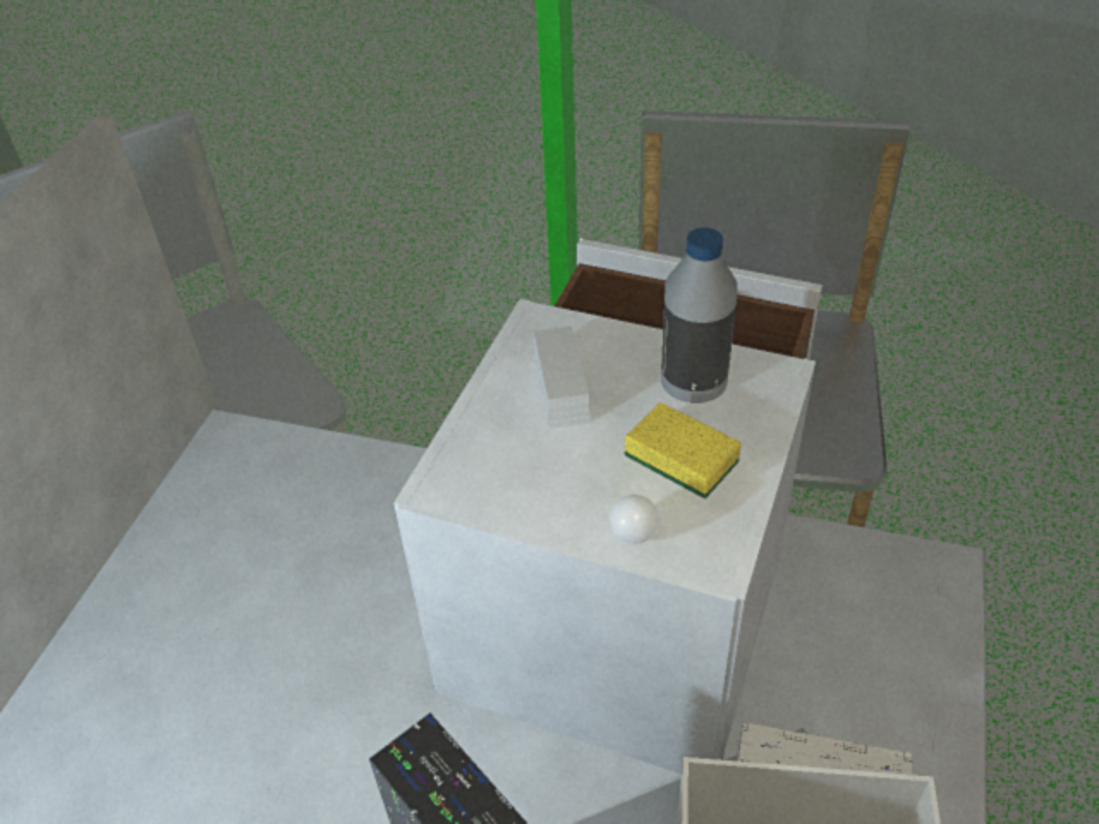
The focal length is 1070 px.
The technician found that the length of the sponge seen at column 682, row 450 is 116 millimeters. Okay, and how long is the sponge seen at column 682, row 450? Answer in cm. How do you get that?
Real span ≈ 11.6 cm (as stated)
No estimate is needed, so the answer is 11.6 cm.
